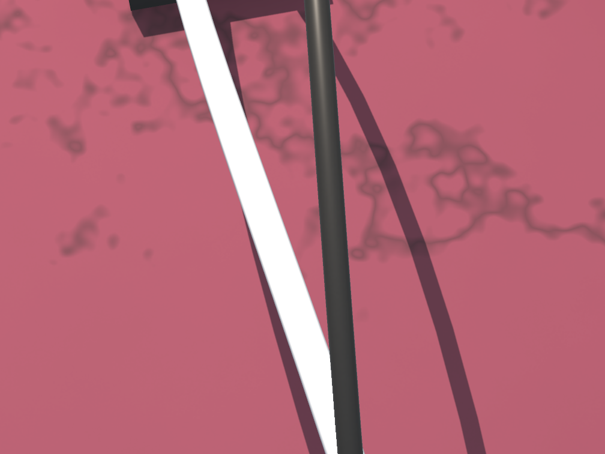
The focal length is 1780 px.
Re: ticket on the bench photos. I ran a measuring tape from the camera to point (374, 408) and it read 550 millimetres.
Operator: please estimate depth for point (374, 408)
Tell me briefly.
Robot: Seen from the camera, point (374, 408) lies at a depth of 550 millimetres.
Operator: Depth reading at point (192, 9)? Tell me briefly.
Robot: The range from the camera to point (192, 9) is 450 millimetres.
